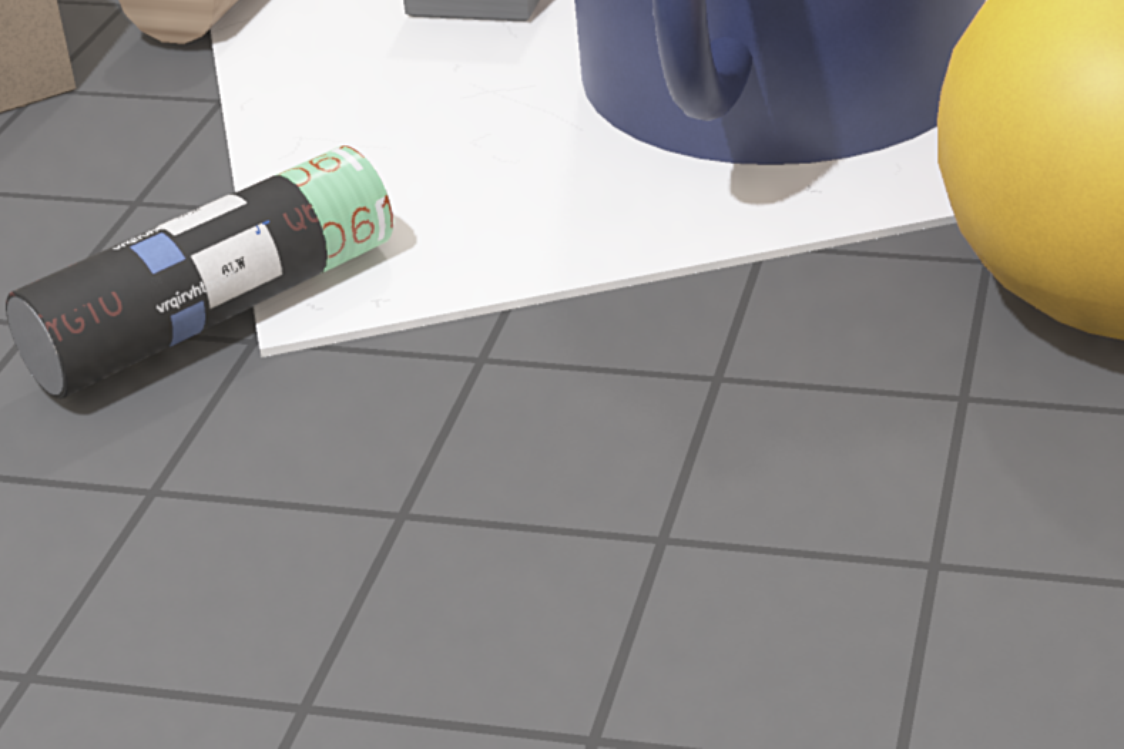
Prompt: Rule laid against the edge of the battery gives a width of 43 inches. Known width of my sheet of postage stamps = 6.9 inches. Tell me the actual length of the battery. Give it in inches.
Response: 2.8 inches

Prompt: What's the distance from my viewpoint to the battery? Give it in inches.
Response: 15.3 inches

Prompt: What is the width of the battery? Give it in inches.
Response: That 43 inches doesn't fit this picture. I'd estimate 0.8 inches.

